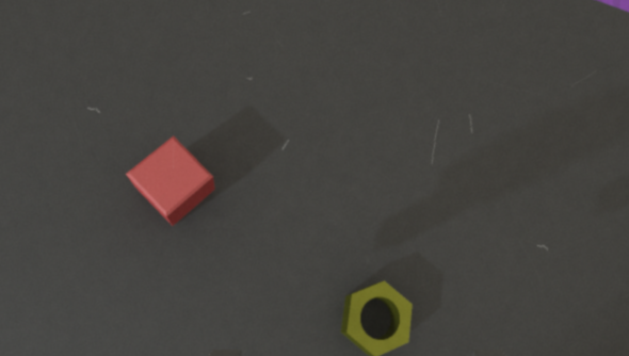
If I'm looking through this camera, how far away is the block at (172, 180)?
about 205 mm
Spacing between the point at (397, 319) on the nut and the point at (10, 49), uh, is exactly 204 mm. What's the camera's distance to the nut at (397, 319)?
about 217 mm
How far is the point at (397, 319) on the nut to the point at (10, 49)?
204 mm
